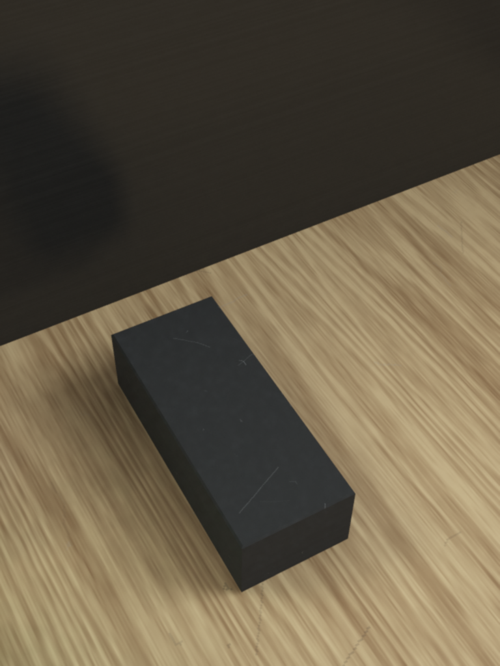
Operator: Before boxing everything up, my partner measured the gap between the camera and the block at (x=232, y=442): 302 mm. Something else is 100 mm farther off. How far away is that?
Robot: That comes to 402 mm.
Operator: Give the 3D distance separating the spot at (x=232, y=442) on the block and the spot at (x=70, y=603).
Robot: Straight line: 69 mm.
